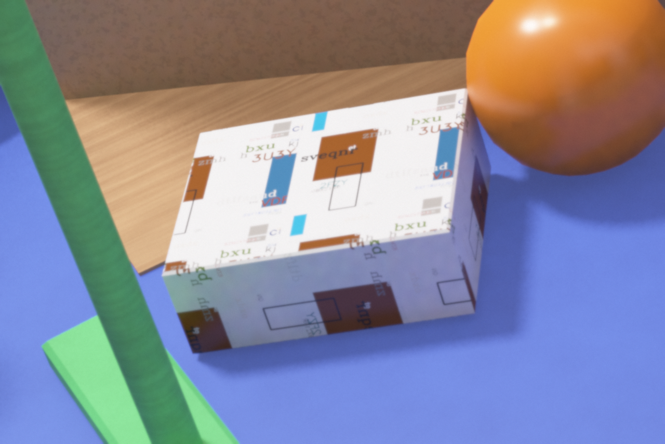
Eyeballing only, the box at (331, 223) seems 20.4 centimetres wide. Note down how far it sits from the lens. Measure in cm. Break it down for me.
Actual size ≈ 9.9 cm
Opposite edges: (170, 244), (487, 198)
Size in pixels = √((487 − 170)² + (244 − 198)²) = 320 px
Focal length ≈ 2590 px
Depth = focal length × actual size ÷ size in pixels = 2590 × 9.9 ÷ 320 = 80.1 cm
